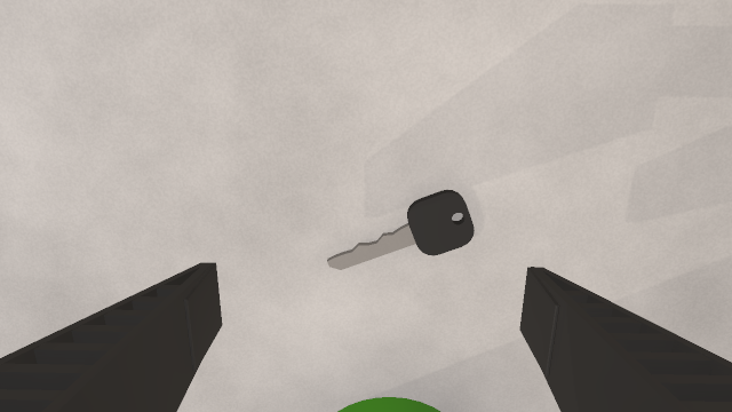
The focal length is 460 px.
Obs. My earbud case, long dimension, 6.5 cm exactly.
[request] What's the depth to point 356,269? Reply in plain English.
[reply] 15.3 cm.
